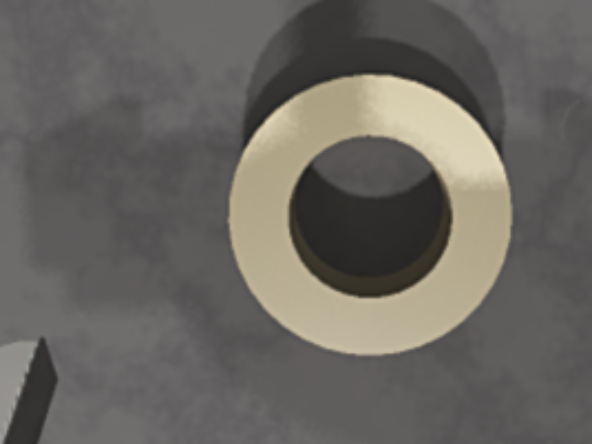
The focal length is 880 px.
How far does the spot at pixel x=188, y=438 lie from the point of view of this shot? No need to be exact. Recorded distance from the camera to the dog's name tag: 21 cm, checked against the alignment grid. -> around 20 cm
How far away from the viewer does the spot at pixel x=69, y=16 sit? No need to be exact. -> around 19 cm
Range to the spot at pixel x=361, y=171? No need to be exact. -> around 19 cm
